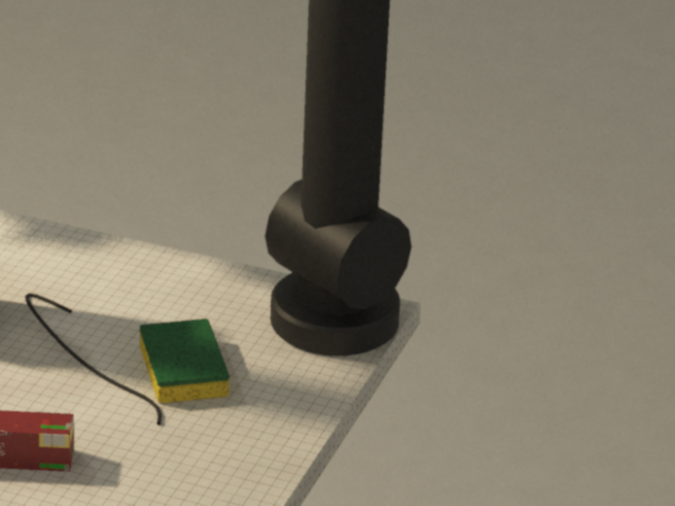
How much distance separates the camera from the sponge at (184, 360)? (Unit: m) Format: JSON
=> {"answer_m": 2.63}
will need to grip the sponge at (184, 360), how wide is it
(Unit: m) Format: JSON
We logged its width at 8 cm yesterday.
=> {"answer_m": 0.08}
